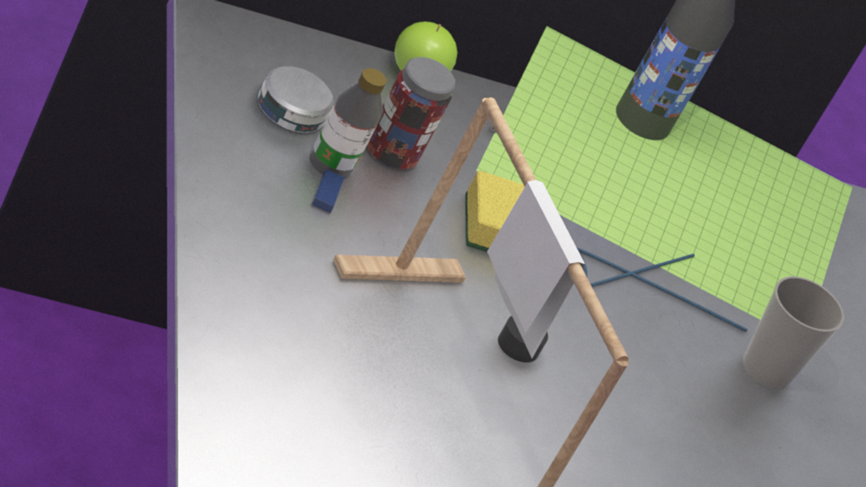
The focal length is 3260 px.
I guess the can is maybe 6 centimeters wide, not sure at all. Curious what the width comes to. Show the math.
Depth ≈ 382.0 cm
Endpoints: (263, 83), (328, 115)
Apparent span = √((328 − 263)² + (115 − 83)²) = 72 px
Real span = depth × apparent span / focal length = 382.0 × 72 / 3260 = 8.4 cm
